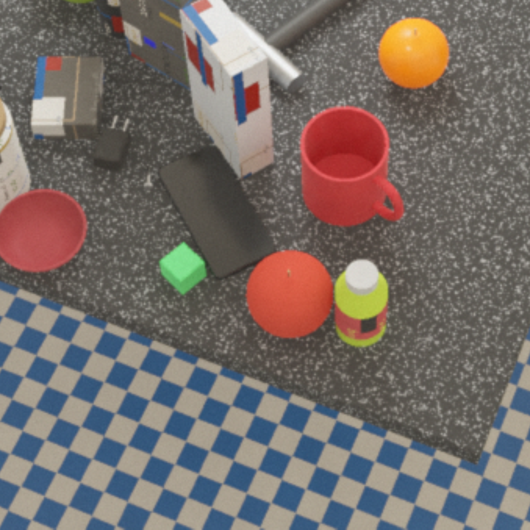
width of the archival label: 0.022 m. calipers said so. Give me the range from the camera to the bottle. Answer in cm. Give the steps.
Physical size ≈ 4.8 cm
Endpoints: (335, 303), (386, 303)
Apparent size = 386 - 335 = 51 px
Focal length ≈ 1590 px
Distance from the camera = focal length * physical size / apparent size = 1590 * 4.8 / 51 = 149.6 cm
